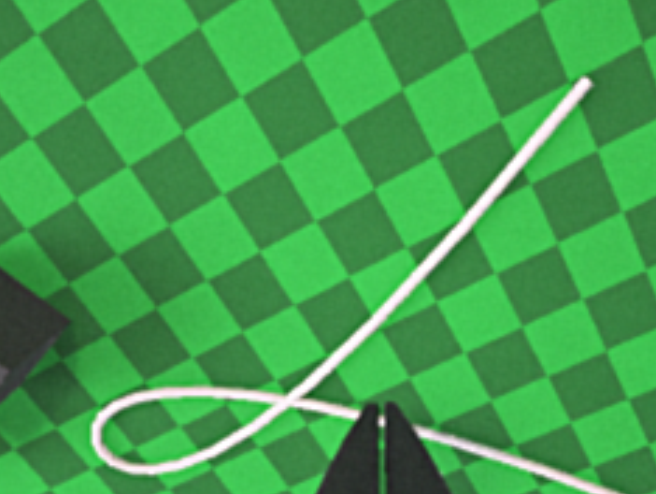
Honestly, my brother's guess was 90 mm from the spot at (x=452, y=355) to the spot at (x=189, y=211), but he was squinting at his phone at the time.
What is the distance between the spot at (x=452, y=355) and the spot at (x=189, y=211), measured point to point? 126 mm
